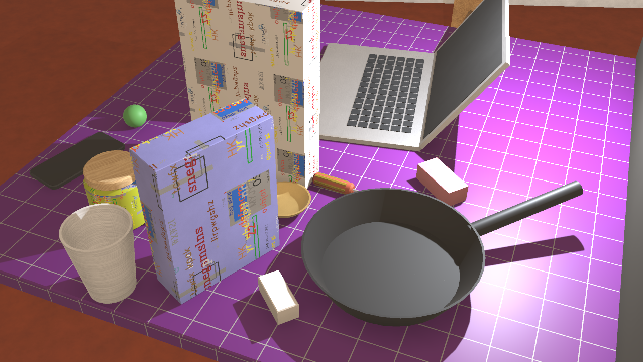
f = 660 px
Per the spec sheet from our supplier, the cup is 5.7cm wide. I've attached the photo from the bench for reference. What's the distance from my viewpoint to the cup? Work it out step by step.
True size = 5.7 cm (given)
Edge pixels: (75, 267), (133, 238)
Size in the image = √((133 − 75)² + (267 − 238)²) = 65 px
Distance = focal length × true size ÷ size in the image = 660 × 5.7 ÷ 65 = 57.9 cm
